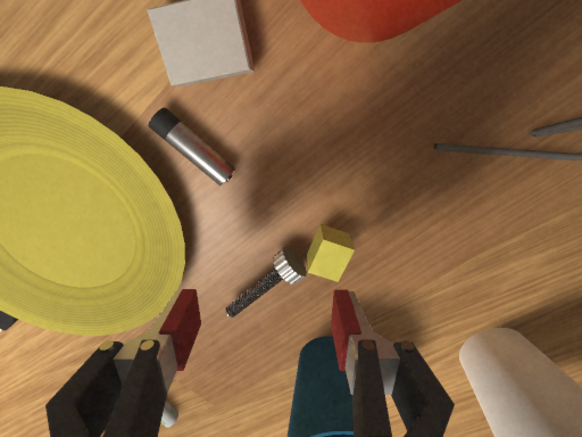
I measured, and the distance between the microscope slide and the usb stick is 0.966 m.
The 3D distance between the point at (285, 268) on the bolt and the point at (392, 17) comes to 0.133 m.
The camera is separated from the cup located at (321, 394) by 0.178 m.
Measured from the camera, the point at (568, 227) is 0.185 m away.
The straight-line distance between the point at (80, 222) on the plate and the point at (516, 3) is 0.277 m.
